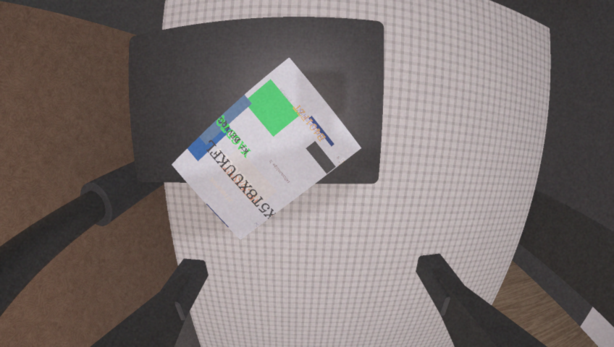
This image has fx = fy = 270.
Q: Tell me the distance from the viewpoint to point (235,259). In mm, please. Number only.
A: 445
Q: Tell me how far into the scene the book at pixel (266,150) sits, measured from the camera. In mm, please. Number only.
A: 356
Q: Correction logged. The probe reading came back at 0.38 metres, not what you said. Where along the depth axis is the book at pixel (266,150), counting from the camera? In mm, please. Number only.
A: 380
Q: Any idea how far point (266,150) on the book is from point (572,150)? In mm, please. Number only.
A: 2415
